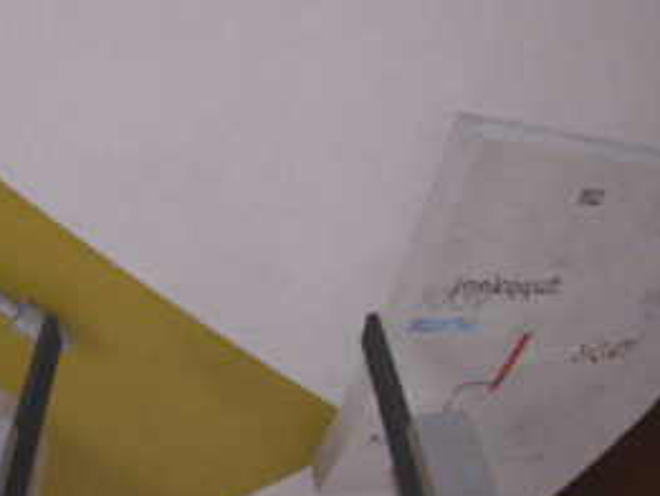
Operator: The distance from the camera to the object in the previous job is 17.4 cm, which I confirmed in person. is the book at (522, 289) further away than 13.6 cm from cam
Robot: Yes
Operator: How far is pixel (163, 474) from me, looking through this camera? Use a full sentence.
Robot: Pixel (163, 474) is at a depth of 25.2 cm.
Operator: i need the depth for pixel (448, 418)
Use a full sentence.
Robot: Pixel (448, 418) has a depth from the camera of 12.1 cm.
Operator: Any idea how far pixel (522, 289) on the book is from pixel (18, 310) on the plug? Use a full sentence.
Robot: The 3D distance between pixel (522, 289) on the book and pixel (18, 310) on the plug comes to 17.2 cm.
